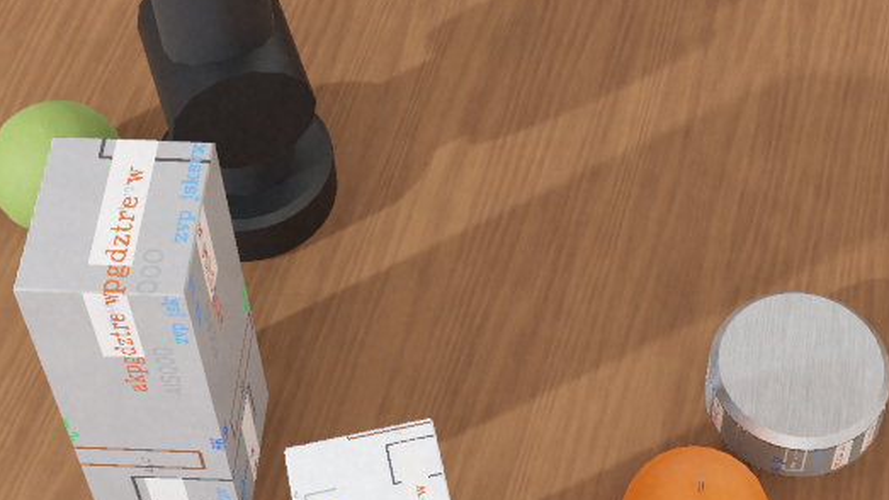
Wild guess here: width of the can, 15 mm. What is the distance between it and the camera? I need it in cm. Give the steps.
True span ≈ 8.2 cm
Endpoints: (709, 362), (884, 405)
Apparent span = √((884 − 709)² + (405 − 362)²) = 180 px
Focal length ≈ 1910 px
Depth = focal length × true span / apparent span = 1910 × 8.2 / 180 = 87.0 cm
